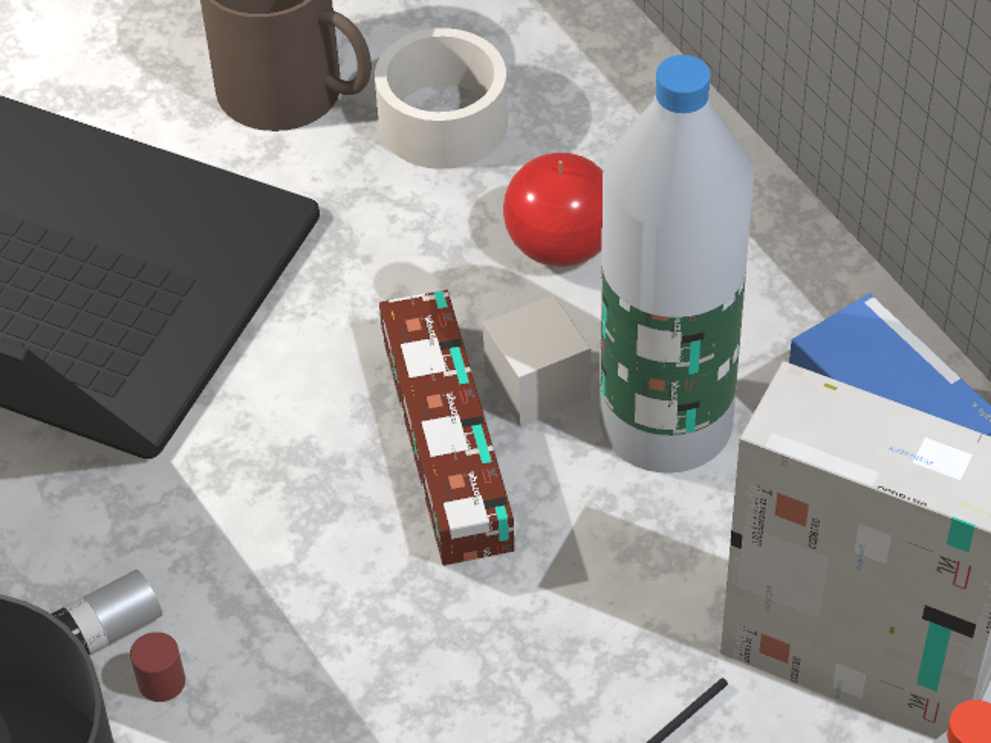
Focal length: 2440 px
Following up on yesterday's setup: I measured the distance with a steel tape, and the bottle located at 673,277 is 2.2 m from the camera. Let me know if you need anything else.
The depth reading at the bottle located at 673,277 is 2.2 m.
